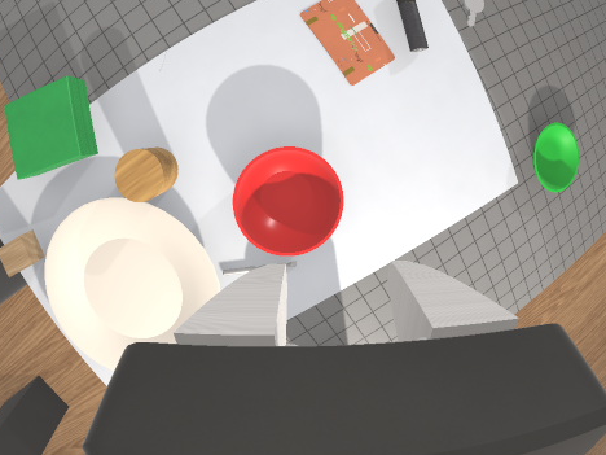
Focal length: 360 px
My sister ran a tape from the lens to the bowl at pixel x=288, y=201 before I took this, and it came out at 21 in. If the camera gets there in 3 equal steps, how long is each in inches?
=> 7
